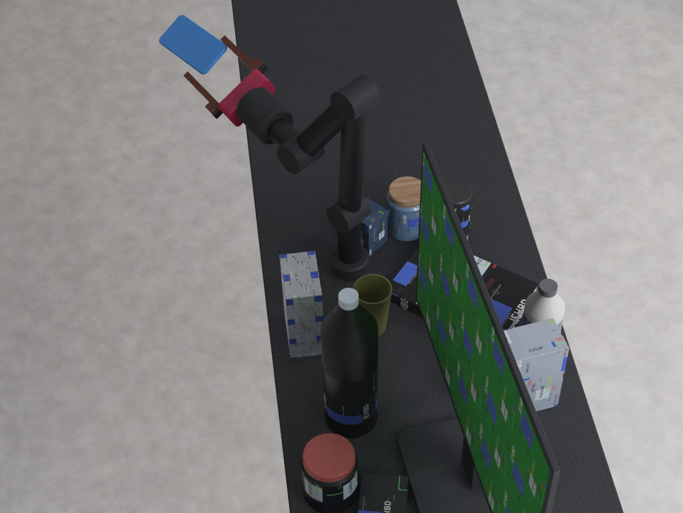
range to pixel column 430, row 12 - 2.7 m
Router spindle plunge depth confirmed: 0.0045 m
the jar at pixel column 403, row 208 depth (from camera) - 2.17 m
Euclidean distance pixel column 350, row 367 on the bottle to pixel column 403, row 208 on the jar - 0.46 m
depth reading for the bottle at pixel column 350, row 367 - 1.8 m
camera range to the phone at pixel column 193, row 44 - 2.15 m
